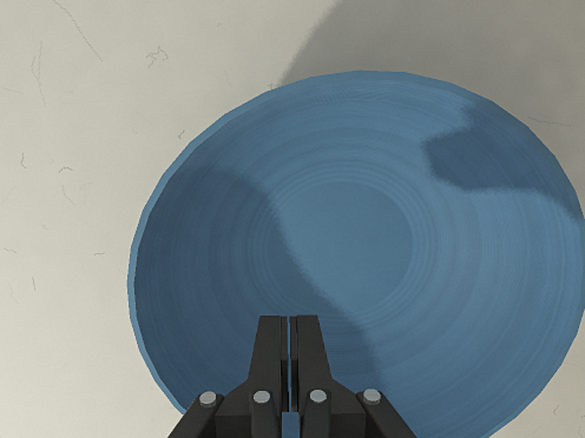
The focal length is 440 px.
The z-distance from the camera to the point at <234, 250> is 23.8 centimetres.
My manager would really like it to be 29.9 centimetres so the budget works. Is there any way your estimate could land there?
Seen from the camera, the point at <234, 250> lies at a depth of 23.8 centimetres.
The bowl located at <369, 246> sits 24.5 centimetres from the camera.
